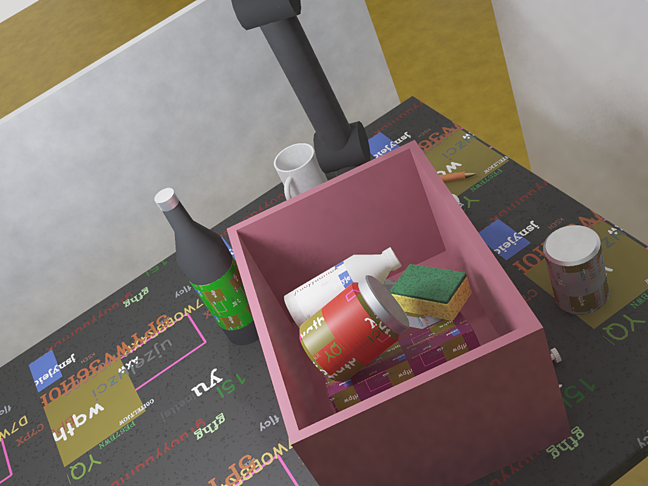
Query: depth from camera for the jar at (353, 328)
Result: Its depth is about 0.968 metres.
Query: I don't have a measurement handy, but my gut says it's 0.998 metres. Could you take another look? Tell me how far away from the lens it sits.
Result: The jar at (353, 328) sits about 0.968 metres away.
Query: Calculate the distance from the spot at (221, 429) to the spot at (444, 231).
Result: The distance is about 0.443 metres.
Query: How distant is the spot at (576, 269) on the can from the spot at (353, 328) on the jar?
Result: 0.329 metres
